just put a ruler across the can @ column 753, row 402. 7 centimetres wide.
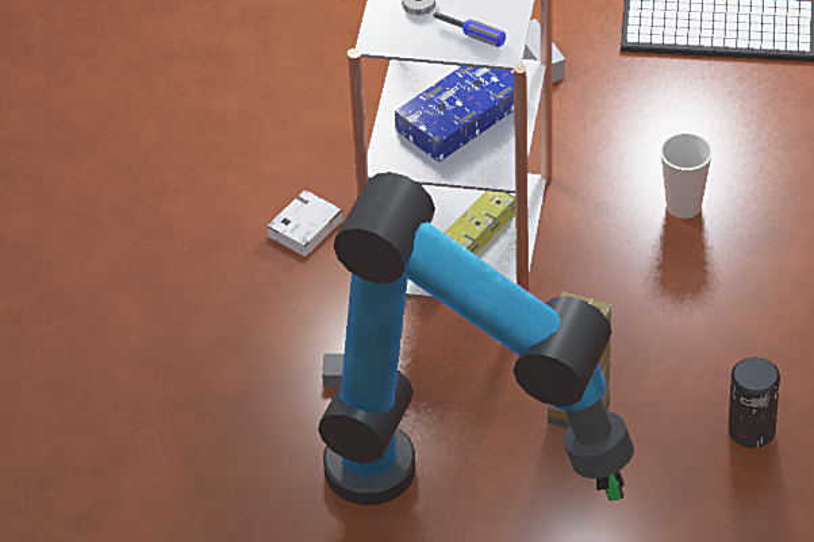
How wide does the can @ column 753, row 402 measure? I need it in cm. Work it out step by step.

True span: about 7.0 cm (as stated)
No estimate is needed, so the answer is 7.0 cm.
